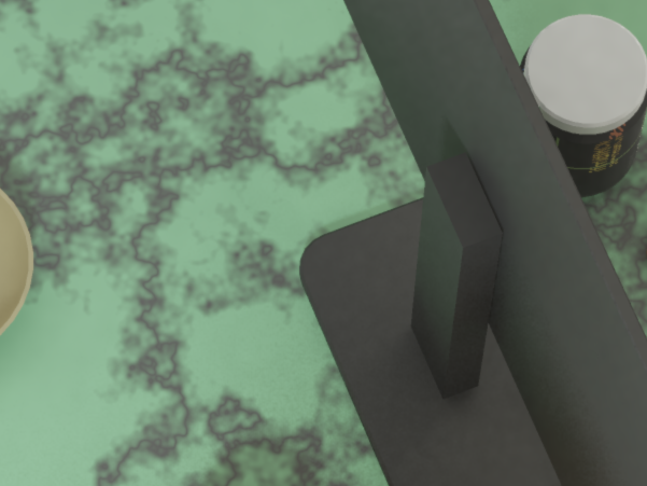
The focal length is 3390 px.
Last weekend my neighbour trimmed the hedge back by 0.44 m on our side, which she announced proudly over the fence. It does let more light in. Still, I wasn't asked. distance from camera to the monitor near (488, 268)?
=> About 2.02 m.
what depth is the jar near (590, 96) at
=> About 2.18 m.
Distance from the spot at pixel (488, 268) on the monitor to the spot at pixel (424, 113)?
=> About 0.12 m.
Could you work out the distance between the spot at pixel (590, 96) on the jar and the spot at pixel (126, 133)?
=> About 0.33 m.
